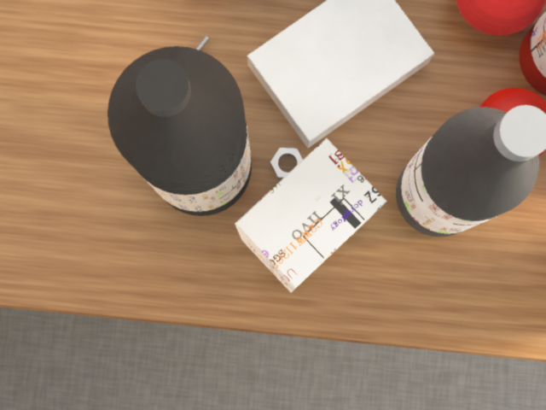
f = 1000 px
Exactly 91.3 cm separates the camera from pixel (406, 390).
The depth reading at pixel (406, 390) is 91.3 cm.
